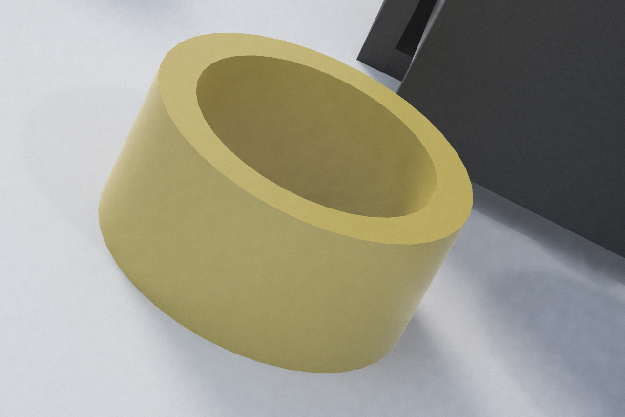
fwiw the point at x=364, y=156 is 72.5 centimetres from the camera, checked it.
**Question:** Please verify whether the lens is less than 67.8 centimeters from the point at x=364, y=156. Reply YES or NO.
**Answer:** NO

